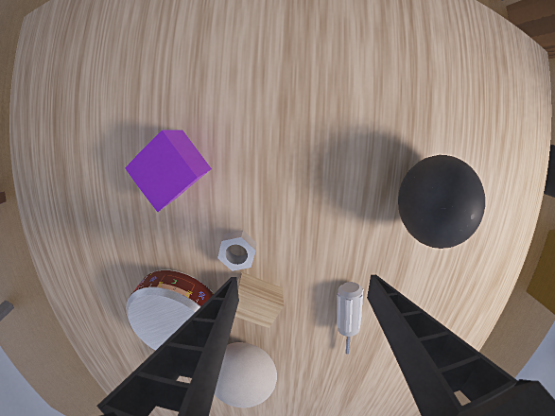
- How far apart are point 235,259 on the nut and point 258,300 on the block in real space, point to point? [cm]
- 3.6 cm
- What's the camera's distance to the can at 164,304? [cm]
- 16.3 cm
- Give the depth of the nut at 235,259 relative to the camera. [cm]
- 18.4 cm
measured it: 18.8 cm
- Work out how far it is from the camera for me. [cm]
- 18.8 cm
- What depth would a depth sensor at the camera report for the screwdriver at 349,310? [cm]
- 18.8 cm
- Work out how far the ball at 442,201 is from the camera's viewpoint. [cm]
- 12.2 cm
